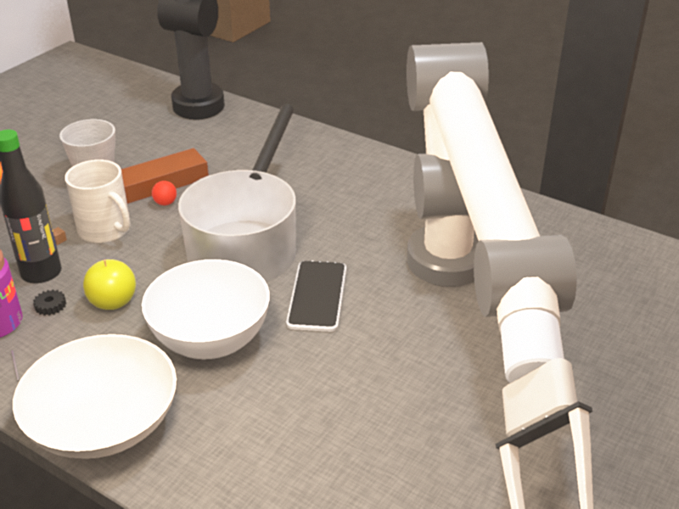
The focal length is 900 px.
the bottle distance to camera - 124.7 centimetres
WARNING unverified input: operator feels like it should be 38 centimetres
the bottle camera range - 124.7 centimetres
